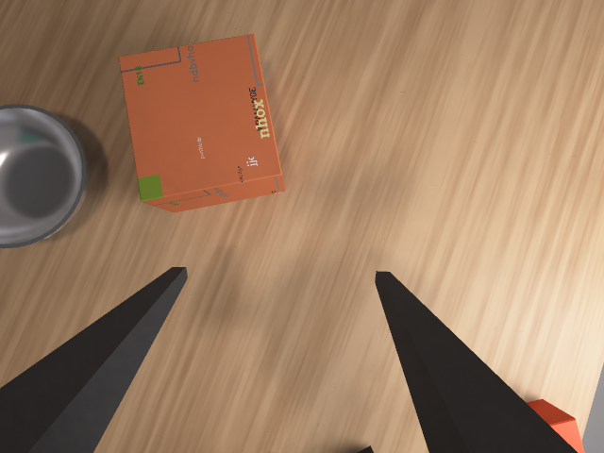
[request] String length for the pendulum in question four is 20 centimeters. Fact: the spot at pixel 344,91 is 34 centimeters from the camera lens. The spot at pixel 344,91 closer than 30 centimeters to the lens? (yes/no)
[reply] No.
